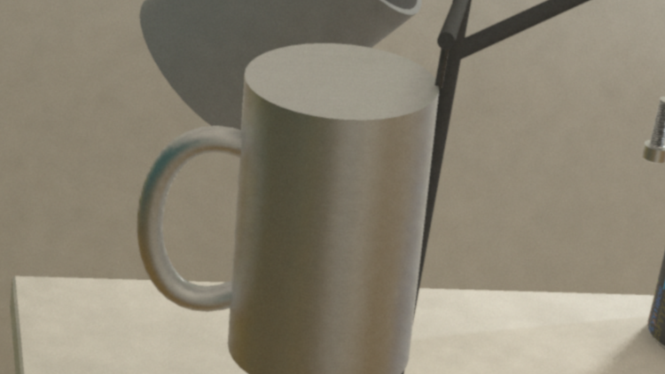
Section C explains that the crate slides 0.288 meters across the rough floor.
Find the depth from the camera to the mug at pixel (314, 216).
The camera is separated from the mug at pixel (314, 216) by 0.694 meters.
